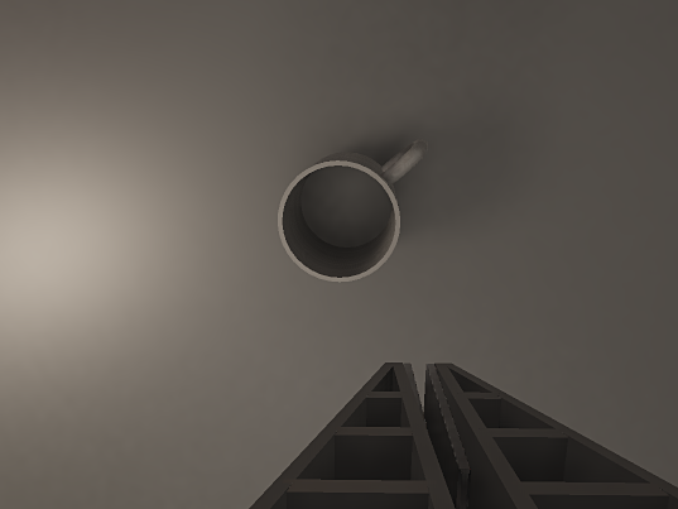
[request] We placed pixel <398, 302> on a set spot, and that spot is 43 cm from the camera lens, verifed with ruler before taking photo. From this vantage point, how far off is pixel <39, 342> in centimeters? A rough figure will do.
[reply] 46
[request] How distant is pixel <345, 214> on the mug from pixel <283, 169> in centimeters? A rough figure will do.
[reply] 6
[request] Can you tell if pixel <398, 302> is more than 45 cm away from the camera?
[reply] No.
